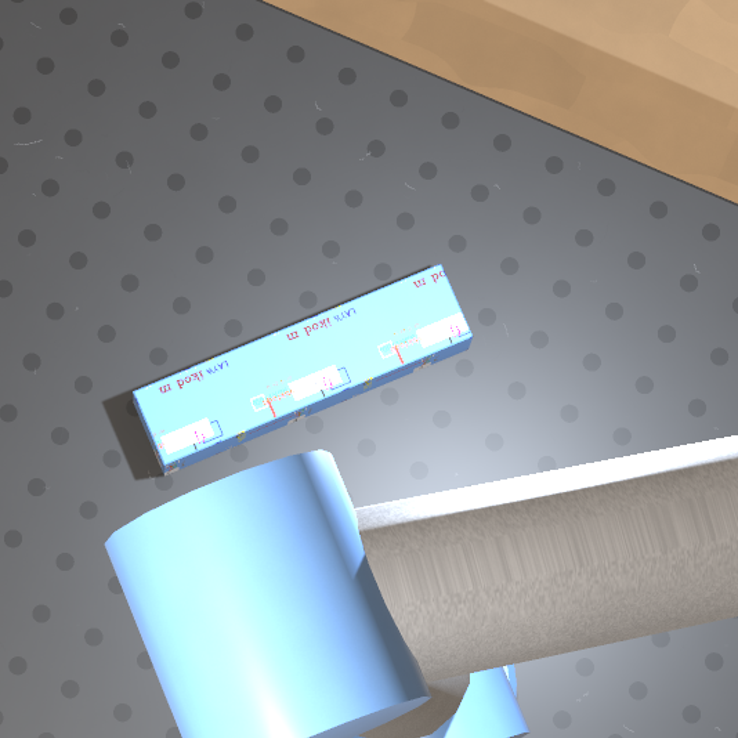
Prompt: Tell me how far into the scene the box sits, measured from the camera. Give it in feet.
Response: ~7 feet

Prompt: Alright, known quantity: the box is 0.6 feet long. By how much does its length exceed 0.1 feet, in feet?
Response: 0.5 feet

